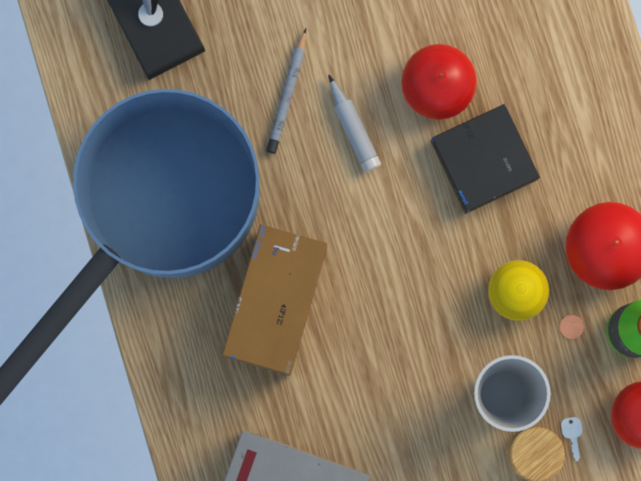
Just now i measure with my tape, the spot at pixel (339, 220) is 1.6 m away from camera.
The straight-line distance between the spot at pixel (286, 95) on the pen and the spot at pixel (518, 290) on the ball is 0.2 m.
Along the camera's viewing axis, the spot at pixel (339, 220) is 1.6 m out.
